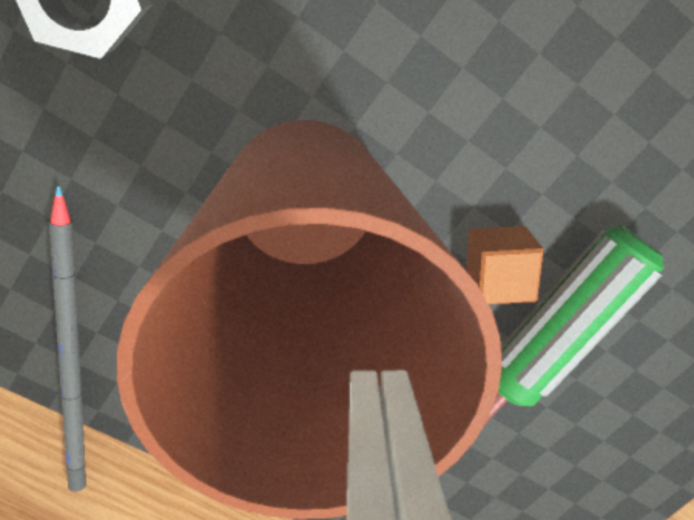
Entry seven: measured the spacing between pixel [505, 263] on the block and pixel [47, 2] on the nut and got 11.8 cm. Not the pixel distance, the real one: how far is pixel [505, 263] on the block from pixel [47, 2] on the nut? From what you told me, 11.8 cm.
